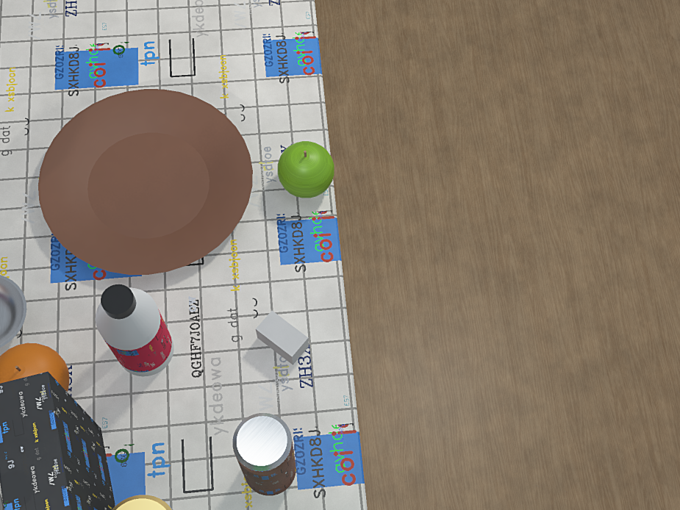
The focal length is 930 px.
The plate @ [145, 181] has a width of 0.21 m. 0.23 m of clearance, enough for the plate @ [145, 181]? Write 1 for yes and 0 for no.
1
